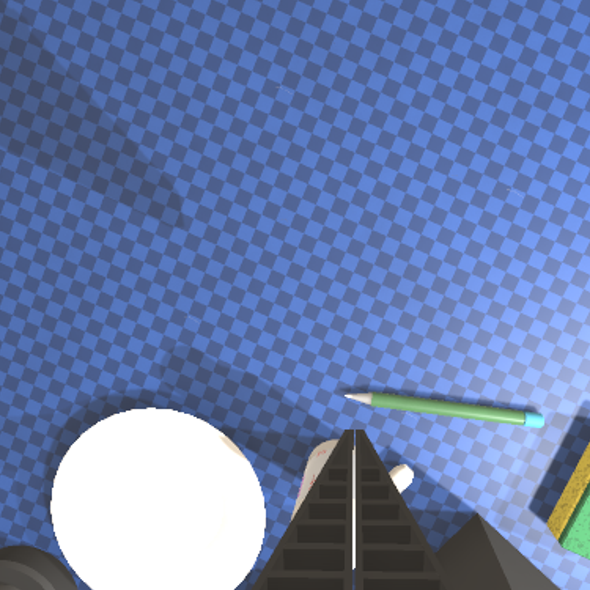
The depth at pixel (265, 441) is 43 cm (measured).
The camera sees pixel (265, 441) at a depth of 43 cm.
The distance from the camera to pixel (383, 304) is 40 cm.
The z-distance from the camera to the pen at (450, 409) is 38.3 cm.
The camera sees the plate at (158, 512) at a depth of 44.9 cm.
